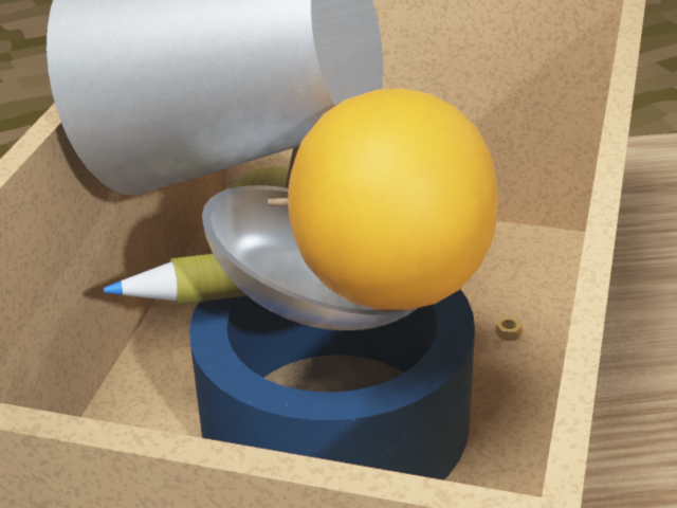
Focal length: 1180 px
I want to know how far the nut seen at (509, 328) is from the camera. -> 49.6 centimetres
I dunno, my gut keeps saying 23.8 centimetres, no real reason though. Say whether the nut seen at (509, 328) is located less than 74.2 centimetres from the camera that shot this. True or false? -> true
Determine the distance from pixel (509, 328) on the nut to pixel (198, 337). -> 14.3 centimetres
